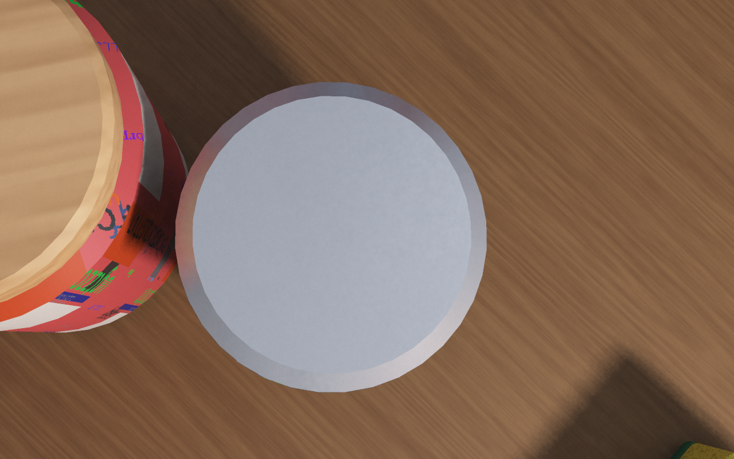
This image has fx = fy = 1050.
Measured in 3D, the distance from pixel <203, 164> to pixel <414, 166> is 1.7 in.
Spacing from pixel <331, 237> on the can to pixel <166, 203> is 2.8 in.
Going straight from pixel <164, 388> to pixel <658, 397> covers 6.3 in.
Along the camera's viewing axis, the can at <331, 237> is 8.6 in out.
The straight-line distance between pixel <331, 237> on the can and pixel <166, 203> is 2.8 in.
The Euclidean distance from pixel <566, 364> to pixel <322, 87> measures 6.2 in.
